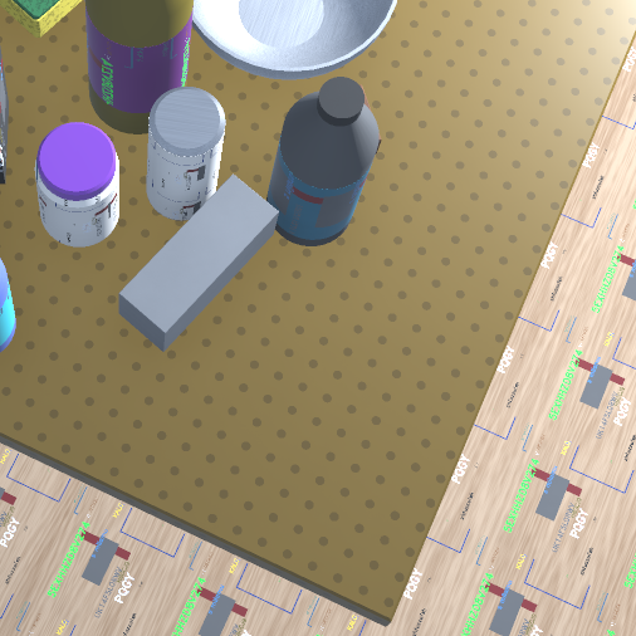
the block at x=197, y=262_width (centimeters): 5
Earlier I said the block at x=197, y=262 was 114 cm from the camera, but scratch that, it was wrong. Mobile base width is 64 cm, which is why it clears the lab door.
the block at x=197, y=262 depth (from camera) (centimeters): 120
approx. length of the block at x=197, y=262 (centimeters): 13
